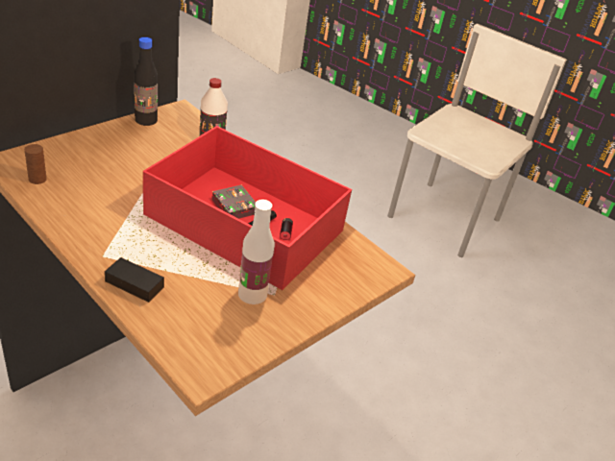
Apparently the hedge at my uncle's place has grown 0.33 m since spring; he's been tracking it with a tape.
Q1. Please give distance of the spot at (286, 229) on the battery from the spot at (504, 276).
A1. About 1.77 m

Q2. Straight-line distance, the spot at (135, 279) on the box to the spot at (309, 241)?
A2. About 0.36 m

